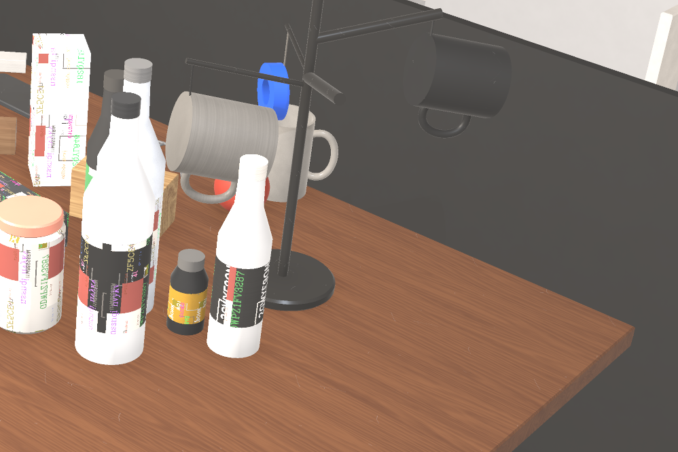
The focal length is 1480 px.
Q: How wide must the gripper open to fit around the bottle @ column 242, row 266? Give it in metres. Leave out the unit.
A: 0.06
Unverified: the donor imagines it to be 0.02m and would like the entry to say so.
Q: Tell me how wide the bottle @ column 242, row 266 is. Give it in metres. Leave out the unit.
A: 0.06
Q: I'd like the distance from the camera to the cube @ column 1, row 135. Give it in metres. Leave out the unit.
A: 2.03
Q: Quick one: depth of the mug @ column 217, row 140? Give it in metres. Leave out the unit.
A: 1.64
